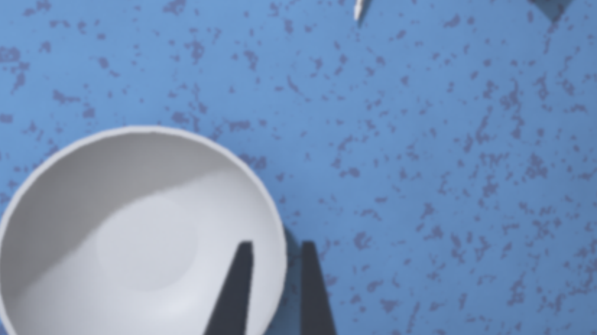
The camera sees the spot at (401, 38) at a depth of 40.4 cm.
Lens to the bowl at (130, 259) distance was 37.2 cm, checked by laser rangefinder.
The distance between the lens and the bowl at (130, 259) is 37.2 cm.
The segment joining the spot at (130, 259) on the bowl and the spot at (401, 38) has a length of 23.2 cm.
